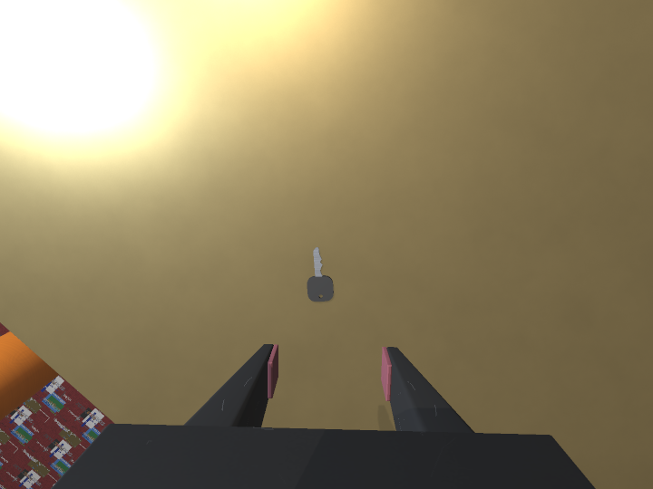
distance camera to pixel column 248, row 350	0.44m
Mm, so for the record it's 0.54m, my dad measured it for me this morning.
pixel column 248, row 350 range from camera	0.54m
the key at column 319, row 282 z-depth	0.51m
